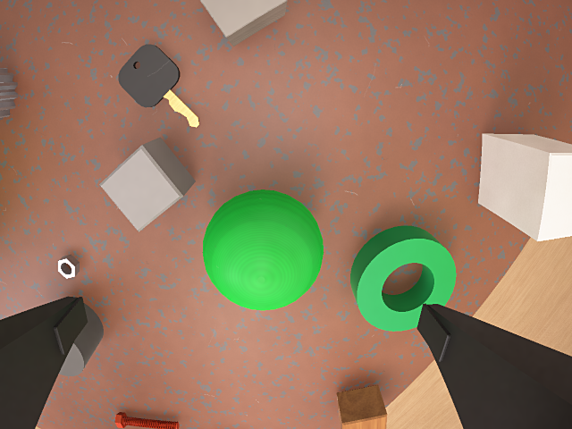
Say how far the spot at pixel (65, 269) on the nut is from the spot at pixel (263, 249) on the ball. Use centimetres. 14.5
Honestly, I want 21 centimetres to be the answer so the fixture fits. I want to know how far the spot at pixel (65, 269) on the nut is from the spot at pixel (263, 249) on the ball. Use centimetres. 14.5
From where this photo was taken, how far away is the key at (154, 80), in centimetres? 16.2
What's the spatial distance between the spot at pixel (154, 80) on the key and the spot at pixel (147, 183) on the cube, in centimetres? 5.5
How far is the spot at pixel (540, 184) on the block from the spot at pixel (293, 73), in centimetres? 13
